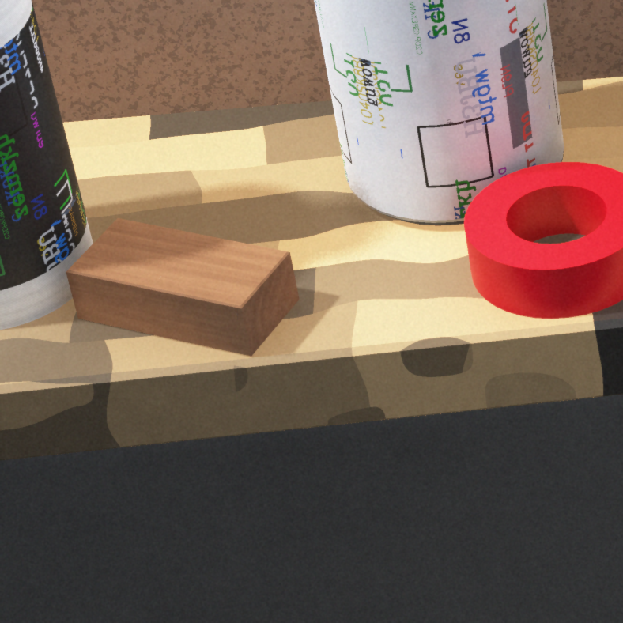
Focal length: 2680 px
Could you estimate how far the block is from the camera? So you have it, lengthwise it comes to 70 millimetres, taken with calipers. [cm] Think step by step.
Real size = 7.0 cm (as stated)
Opposite edges: (73, 264), (291, 308)
Size in the image = √((291 - 73)² + (308 - 264)²) = 222 px
Distance from the camera = focal length · real size / size in the image = 2680 · 7.0 / 222 = 84.5 cm
